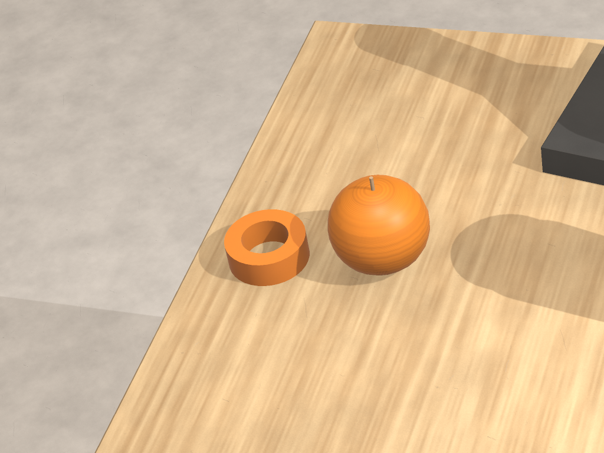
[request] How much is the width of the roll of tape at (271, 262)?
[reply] ~2.1 inches
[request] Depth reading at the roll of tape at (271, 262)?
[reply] ~45.4 inches
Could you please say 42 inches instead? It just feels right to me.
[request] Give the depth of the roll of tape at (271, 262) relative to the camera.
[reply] ~45.4 inches
